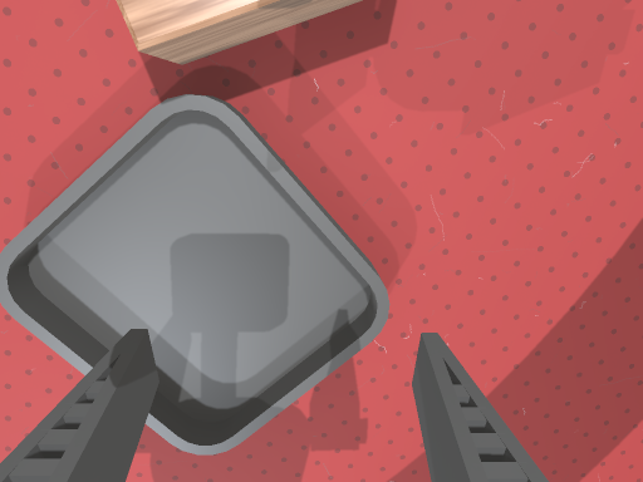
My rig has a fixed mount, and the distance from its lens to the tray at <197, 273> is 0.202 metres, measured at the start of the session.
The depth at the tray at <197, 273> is 0.202 metres.
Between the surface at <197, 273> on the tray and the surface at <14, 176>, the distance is 0.083 metres.
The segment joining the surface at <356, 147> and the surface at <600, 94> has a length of 0.108 metres.
